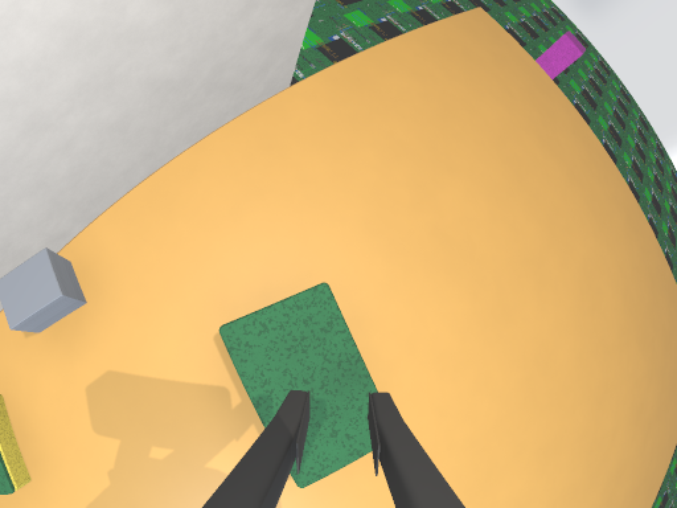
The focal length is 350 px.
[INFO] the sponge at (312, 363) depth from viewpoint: 0.195 metres
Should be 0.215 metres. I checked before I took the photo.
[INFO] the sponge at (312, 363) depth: 0.215 metres
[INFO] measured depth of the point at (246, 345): 0.206 metres
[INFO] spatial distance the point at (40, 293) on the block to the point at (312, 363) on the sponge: 0.19 metres
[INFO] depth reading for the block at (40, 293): 0.169 metres
